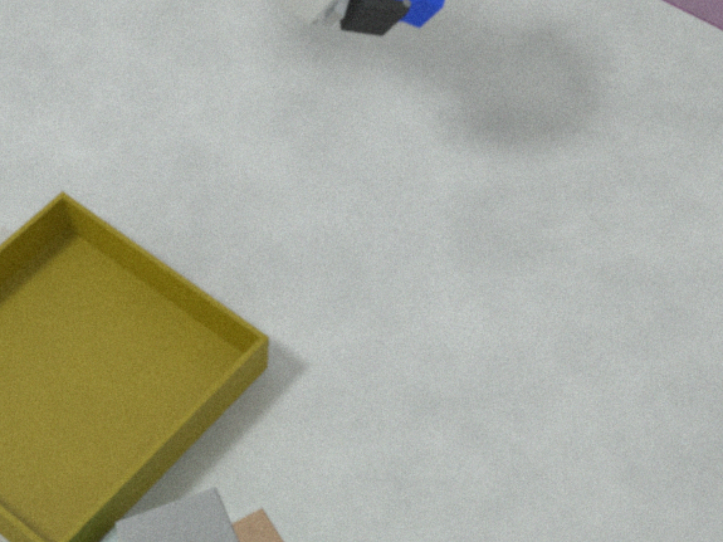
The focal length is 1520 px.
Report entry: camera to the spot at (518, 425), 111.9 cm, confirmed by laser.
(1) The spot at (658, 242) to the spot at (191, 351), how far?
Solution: 38.4 cm
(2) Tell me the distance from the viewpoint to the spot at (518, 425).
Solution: 111.9 cm
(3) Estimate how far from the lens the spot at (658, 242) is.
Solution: 122.5 cm
